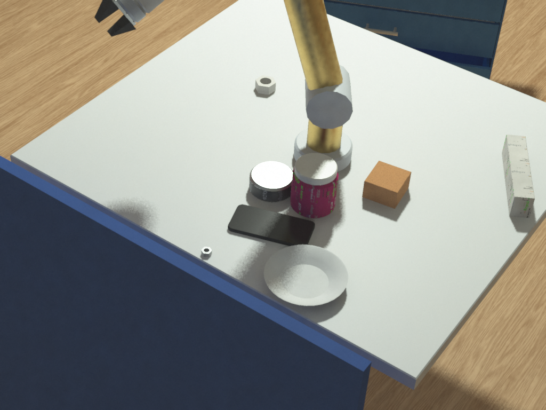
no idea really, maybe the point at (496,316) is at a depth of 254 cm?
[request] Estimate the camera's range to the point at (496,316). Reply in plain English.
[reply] The camera is 264 cm from the point at (496,316).
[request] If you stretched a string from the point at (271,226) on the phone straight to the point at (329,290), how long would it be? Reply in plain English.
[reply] Around 18 cm.
